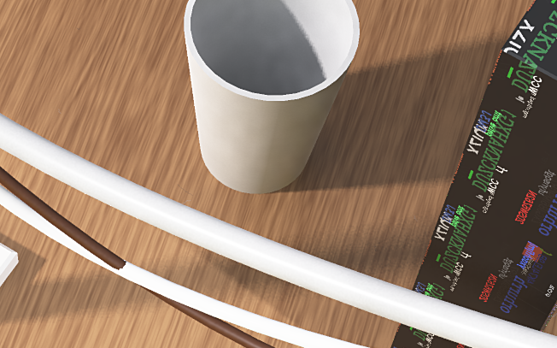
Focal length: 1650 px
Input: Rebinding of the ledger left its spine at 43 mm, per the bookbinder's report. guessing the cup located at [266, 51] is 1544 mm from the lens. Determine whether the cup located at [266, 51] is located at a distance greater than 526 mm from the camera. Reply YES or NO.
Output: YES
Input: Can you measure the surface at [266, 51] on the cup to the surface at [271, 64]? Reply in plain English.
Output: Just about 10 mm.
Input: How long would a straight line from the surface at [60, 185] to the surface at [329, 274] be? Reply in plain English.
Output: About 361 mm.
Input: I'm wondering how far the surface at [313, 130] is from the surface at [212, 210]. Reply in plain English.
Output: approx 79 mm
